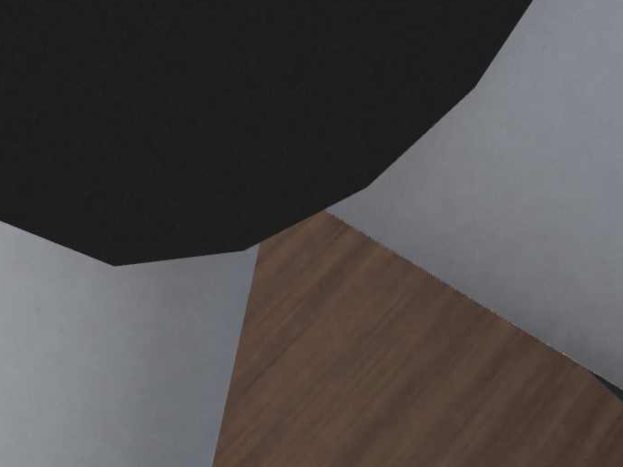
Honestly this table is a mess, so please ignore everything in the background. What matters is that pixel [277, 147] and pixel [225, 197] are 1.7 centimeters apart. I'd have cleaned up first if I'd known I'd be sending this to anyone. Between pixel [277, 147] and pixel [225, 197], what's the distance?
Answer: 1.7 centimeters
